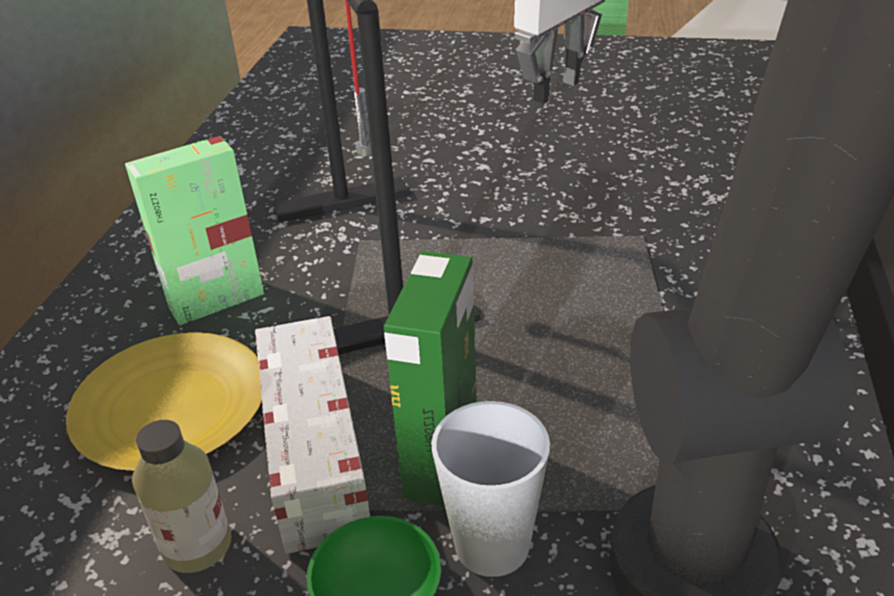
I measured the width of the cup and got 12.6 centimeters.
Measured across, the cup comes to 12.6 centimeters.
